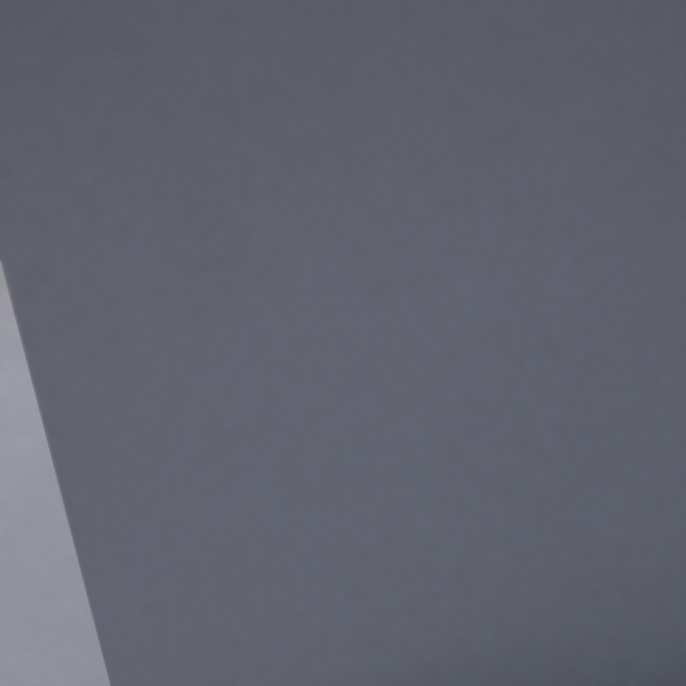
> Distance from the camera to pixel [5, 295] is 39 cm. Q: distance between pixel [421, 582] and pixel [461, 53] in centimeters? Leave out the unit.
10.7
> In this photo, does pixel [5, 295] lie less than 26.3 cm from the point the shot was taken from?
No
